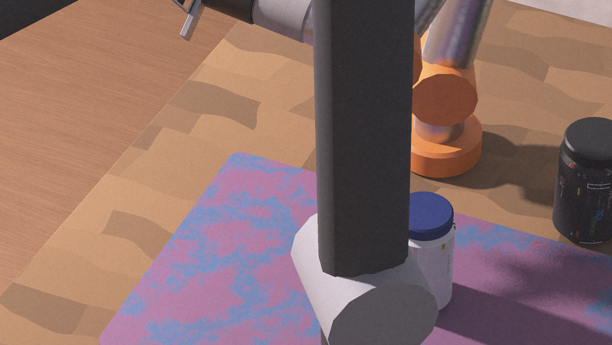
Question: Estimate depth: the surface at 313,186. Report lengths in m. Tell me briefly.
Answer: Around 1.72 metres.

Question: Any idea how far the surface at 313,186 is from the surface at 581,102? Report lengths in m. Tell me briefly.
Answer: That's roughly 0.33 metres.

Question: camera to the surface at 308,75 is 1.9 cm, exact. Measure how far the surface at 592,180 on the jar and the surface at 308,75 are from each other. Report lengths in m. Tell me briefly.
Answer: Roughly 0.41 metres.

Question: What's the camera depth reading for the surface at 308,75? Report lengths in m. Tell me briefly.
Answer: About 1.86 metres, going by the photo. Is 1.9 cm a typo?

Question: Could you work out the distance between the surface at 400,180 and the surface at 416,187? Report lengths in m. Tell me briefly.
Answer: Approximately 0.49 metres.

